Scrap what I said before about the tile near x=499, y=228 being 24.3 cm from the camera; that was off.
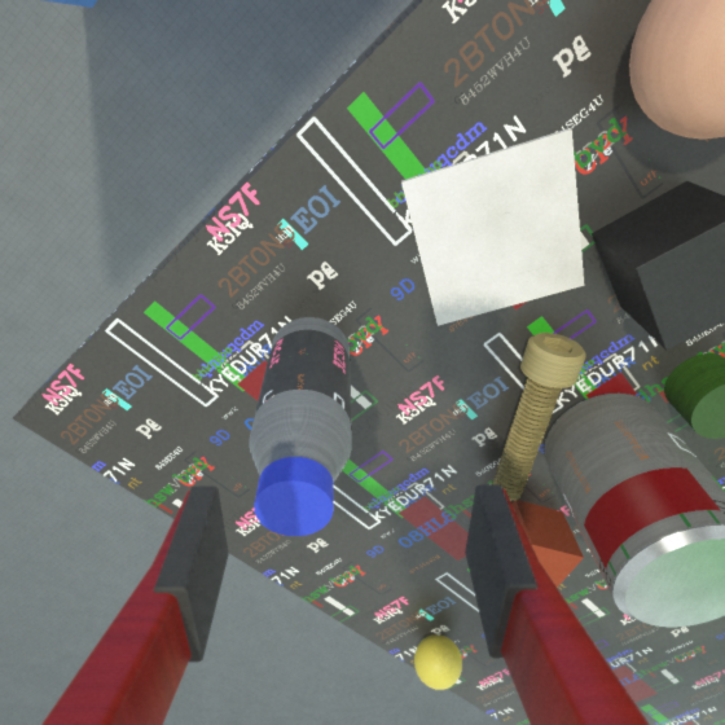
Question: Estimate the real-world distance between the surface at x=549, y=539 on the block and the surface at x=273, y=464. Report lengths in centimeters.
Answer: About 22.7 cm.

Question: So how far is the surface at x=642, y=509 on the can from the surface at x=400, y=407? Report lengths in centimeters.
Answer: About 13.9 cm.

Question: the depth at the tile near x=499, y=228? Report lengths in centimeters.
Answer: About 26.3 cm.

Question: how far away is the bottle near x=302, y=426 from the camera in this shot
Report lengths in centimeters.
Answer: About 21.3 cm.

